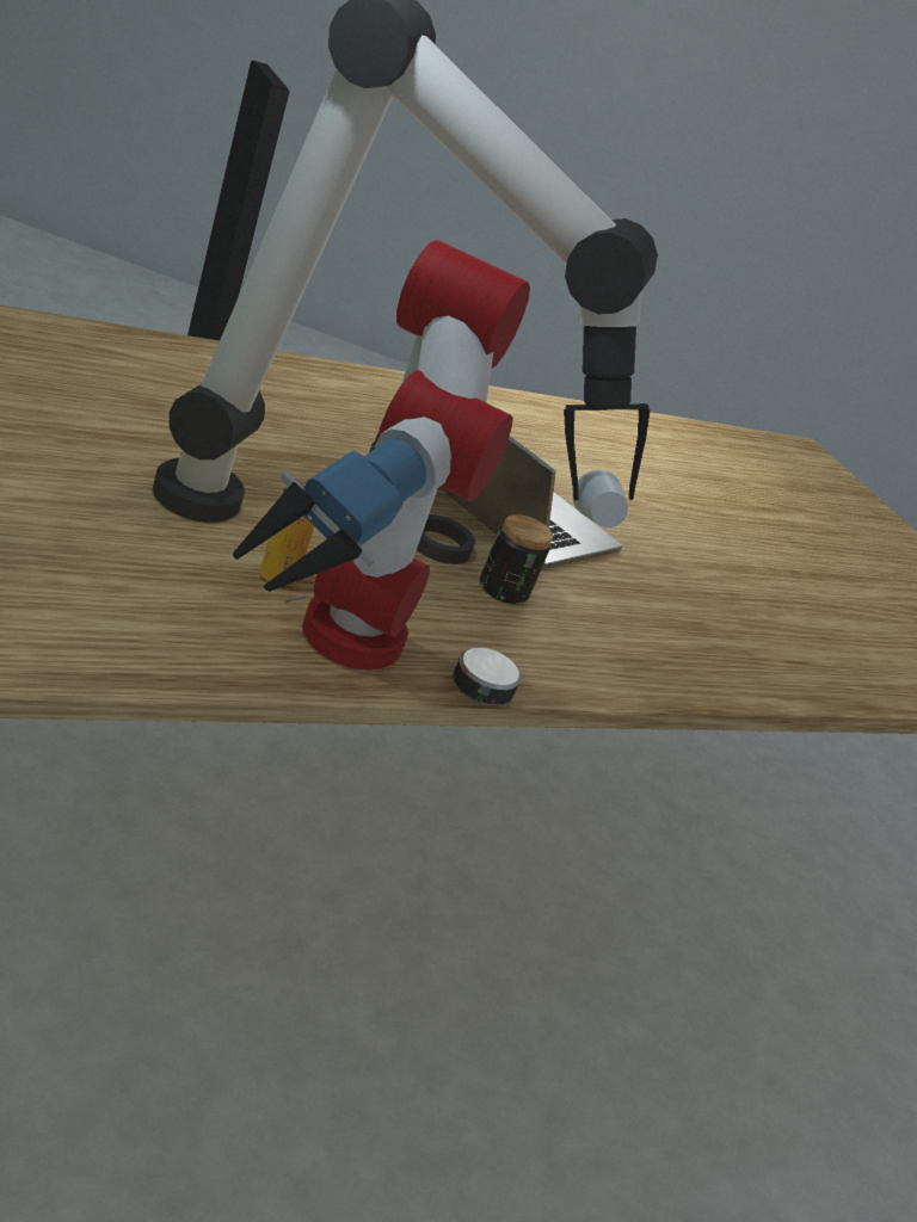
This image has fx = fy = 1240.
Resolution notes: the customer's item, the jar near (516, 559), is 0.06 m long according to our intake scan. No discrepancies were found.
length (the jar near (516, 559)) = 0.06 m.
